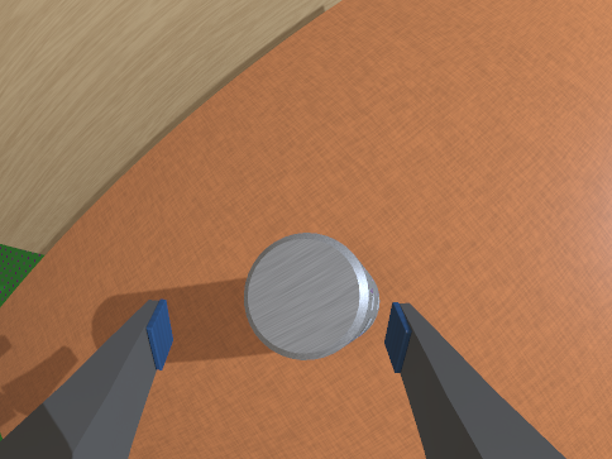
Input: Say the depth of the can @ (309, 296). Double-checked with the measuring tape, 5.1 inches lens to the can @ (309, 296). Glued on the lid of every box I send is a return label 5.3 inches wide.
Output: 5.1 inches
